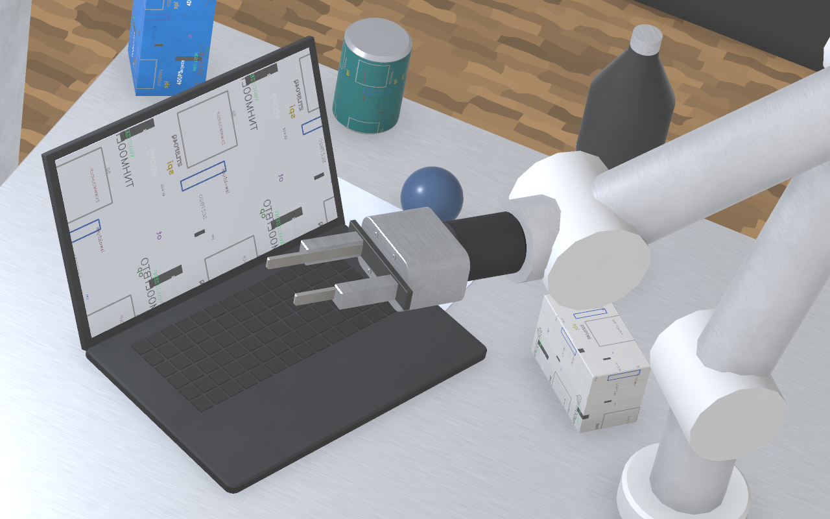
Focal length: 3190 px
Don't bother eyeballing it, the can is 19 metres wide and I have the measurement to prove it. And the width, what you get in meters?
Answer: I think there's been a mix-up: it looks like 0.07 metres, not 19 metres.
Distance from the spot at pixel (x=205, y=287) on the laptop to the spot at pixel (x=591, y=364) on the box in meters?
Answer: Somewhere around 0.4 metres.
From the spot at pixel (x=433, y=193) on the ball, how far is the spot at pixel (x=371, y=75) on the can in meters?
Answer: ~0.17 metres
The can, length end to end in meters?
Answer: 0.13 metres, roughly.
